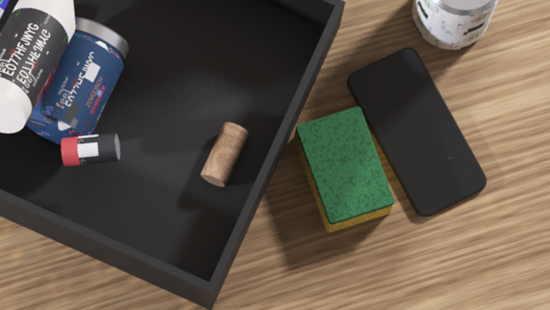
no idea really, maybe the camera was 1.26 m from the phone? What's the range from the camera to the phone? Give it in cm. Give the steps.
True span ≈ 7.5 cm
Endpoints: (382, 150), (450, 113)
Apparent span = √((450 − 382)² + (150 − 113)²) = 77 px
Focal length ≈ 2540 px
Distance from the camera = focal length × true span ÷ apparent span = 2540 × 7.5 ÷ 77 = 247.4 cm
